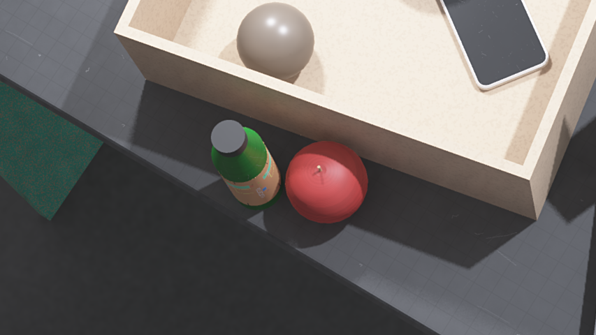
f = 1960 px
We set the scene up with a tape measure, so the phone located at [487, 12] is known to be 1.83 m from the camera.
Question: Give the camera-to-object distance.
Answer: 1.83 m

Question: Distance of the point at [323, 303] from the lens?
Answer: Roughly 2.72 m

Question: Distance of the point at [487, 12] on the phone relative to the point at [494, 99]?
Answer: Roughly 0.08 m

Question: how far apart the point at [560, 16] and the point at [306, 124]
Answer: Roughly 0.26 m

